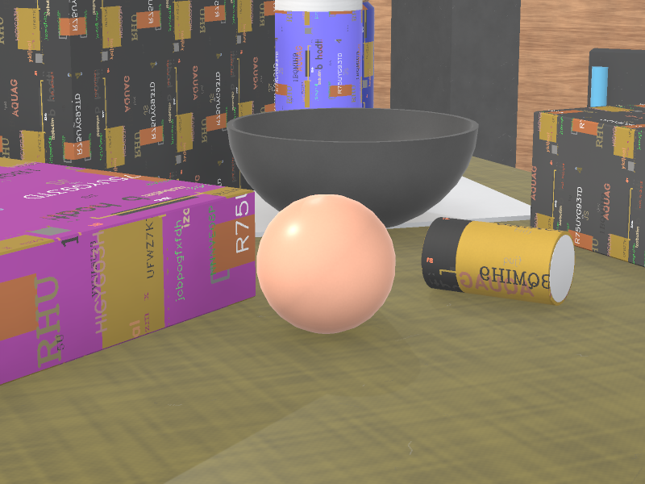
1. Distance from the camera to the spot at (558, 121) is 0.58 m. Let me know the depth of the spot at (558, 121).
It's 0.58 m away.
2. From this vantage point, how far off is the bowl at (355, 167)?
It's 0.56 m away.
